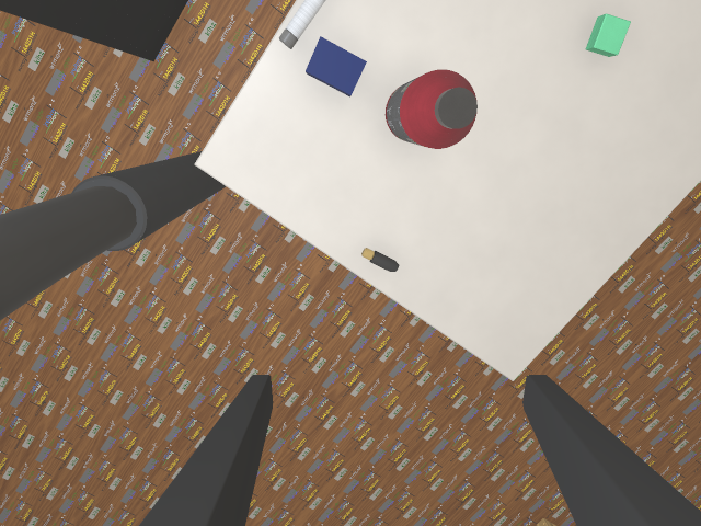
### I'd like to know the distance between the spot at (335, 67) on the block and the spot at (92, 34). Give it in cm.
60.5 centimetres

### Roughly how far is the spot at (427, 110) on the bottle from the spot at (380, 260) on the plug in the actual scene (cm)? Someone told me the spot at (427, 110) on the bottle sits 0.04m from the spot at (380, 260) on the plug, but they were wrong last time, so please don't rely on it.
22.8 centimetres

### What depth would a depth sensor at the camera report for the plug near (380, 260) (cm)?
55.6 centimetres

